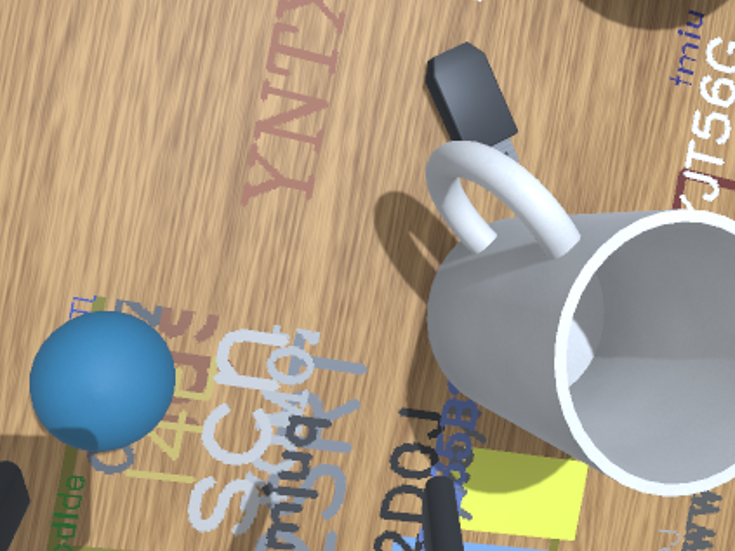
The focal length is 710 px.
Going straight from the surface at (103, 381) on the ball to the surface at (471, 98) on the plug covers 0.146 m.
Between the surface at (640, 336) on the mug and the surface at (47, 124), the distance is 0.202 m.
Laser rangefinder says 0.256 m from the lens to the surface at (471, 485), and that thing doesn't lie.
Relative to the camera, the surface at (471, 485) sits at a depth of 0.256 m.
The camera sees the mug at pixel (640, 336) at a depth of 0.241 m.
